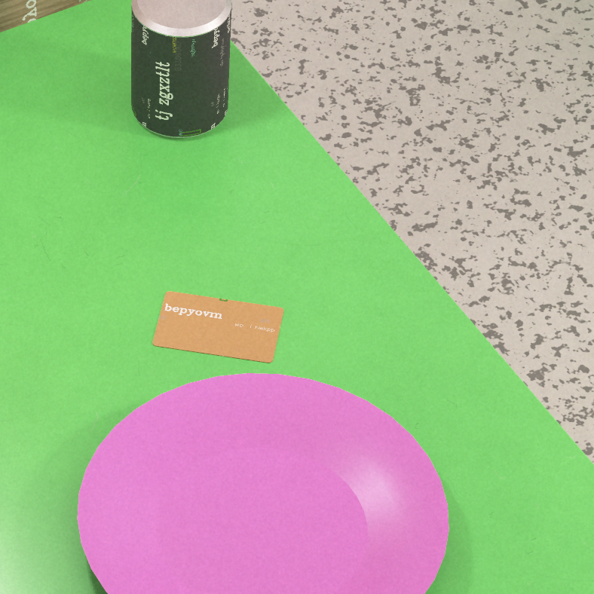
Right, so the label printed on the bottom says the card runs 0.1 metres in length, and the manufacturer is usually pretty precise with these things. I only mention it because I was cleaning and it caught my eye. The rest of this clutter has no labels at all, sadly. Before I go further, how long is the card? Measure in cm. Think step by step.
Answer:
True span: about 10.0 cm (given)
So the length is 10.0 cm.
